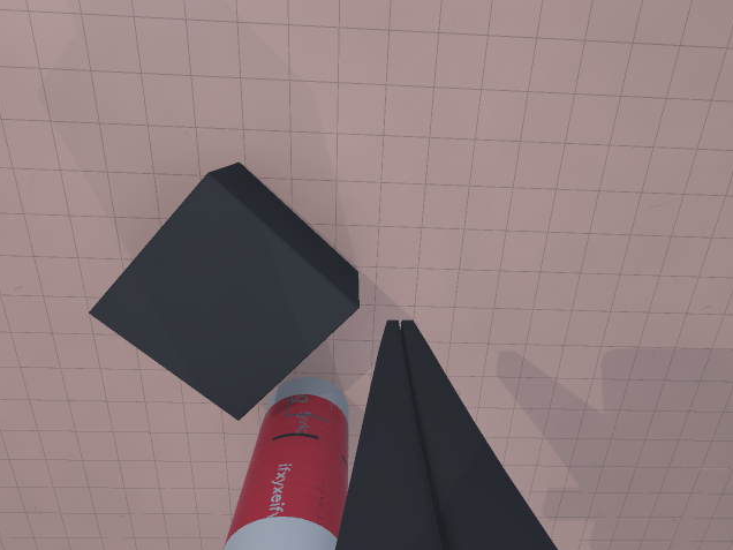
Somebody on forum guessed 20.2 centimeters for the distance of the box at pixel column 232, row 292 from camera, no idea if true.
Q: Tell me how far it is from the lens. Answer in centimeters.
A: The box at pixel column 232, row 292 sits about 15.6 cm away.
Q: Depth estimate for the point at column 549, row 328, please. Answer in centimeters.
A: Depth: 21.3 cm.
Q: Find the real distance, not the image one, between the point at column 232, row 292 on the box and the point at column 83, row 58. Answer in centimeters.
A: Straight line: 11.2 cm.
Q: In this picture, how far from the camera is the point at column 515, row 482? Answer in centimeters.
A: 24.7 cm, roughly.
